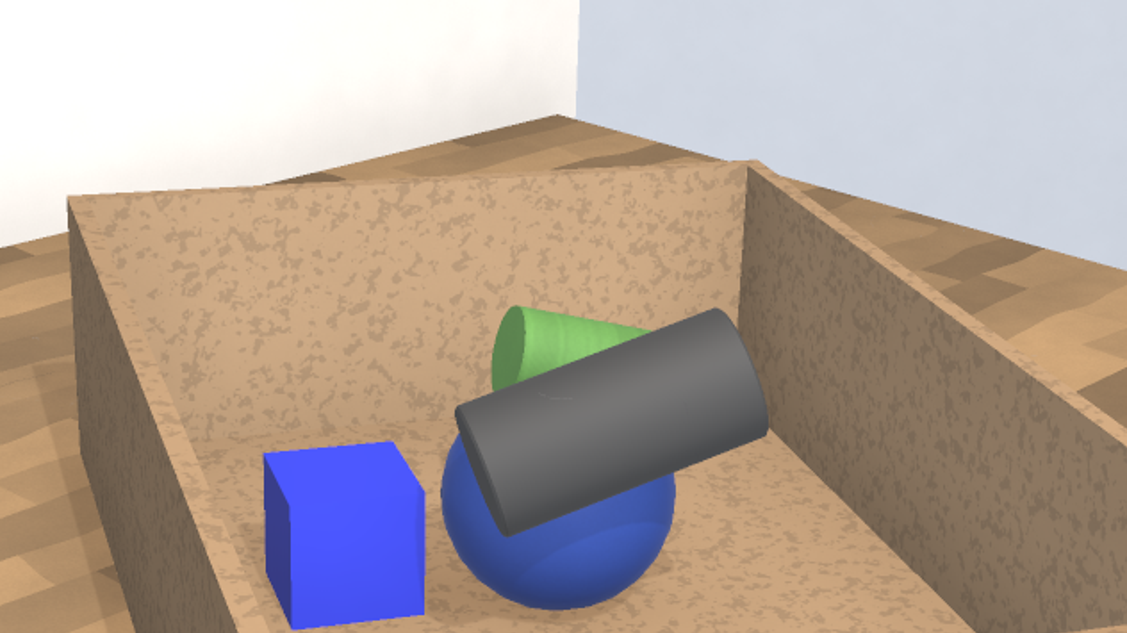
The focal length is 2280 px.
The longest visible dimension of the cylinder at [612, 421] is 6.6 cm.
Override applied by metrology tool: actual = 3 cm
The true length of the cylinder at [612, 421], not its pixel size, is 3 cm.
